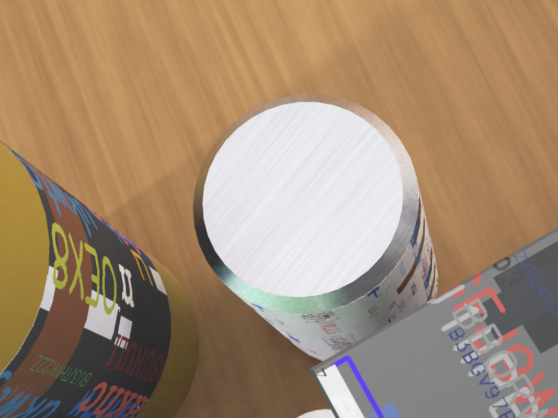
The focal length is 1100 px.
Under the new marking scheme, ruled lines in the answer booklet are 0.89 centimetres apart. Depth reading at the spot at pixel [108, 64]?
47.6 centimetres
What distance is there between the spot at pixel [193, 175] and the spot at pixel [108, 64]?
6.6 centimetres
